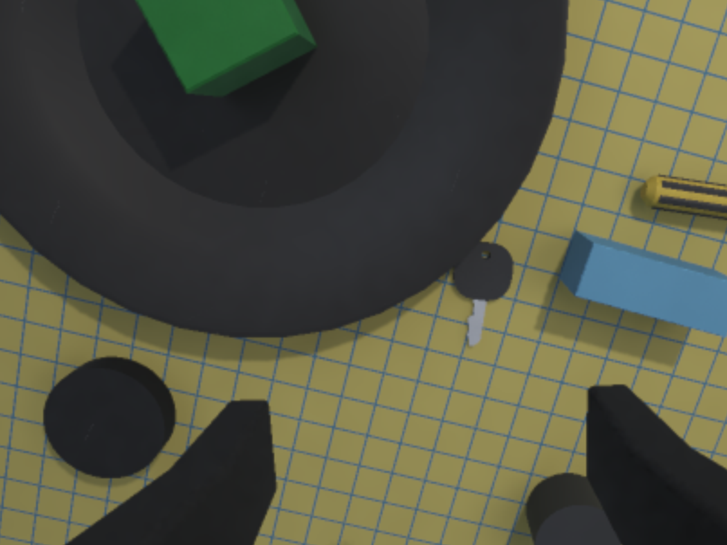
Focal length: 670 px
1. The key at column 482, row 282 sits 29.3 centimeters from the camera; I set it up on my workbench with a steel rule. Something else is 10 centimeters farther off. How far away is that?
Going by the figure you gave, it's 39.3 centimeters.
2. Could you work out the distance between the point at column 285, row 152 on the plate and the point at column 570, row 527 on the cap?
Straight line: 20.7 centimeters.
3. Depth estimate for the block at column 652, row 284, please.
The camera is 25.9 centimeters from the block at column 652, row 284.
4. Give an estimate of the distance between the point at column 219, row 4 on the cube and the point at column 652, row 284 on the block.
Straight line: 19.2 centimeters.
